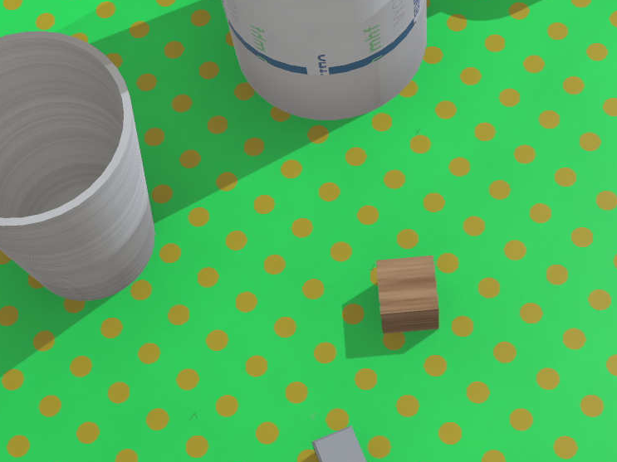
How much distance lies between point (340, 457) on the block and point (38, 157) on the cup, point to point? 17.8 cm
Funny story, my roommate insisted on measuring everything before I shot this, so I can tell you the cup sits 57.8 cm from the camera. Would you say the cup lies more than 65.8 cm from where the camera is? No
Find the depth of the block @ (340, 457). 53.2 cm
